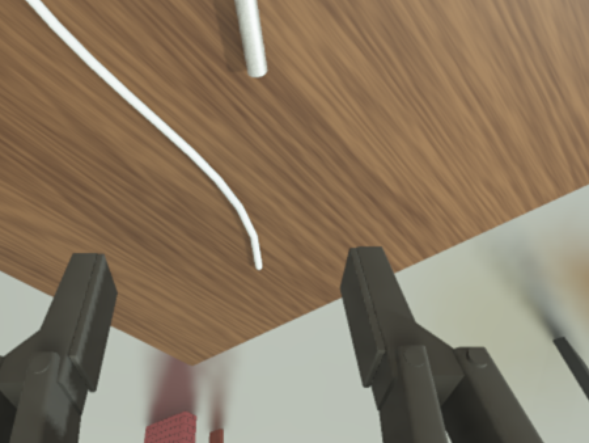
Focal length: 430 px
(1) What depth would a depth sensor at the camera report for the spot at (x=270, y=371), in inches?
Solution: 97.2 inches
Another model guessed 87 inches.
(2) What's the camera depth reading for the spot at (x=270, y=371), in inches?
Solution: 97.2 inches
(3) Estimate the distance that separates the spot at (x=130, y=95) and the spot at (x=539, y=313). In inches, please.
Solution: 93.7 inches
